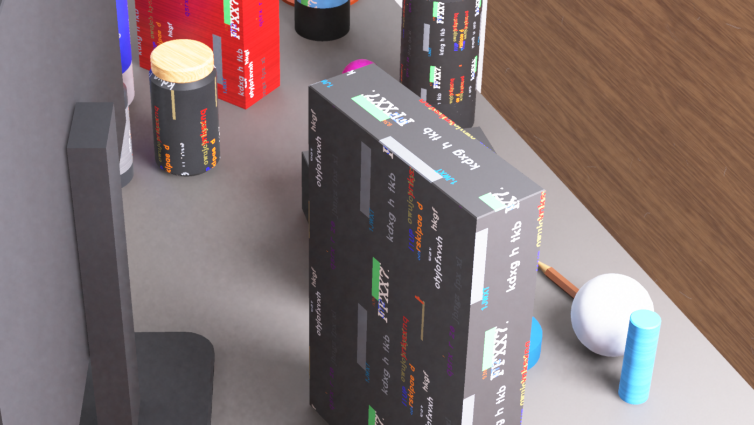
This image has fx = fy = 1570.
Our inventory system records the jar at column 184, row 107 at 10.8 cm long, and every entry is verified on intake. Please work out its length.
10.8 cm
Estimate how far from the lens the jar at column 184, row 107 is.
about 121 cm
